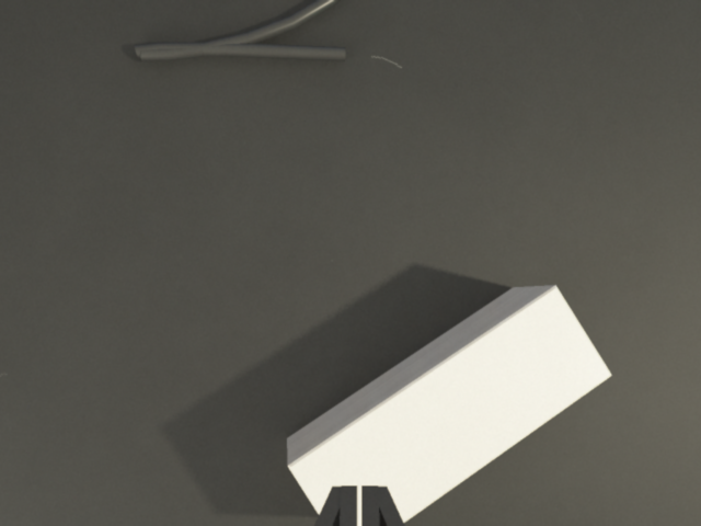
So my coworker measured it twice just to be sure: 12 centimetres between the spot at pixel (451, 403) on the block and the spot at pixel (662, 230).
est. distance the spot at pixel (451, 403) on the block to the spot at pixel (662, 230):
12 centimetres
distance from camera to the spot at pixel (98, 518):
22.5 centimetres
